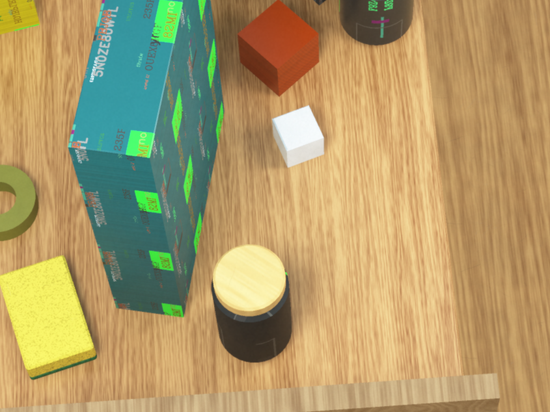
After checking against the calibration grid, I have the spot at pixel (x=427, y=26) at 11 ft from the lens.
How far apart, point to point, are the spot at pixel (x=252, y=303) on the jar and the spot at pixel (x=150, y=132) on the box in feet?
1 ft.

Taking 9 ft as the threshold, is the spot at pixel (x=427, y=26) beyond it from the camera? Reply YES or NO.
YES.

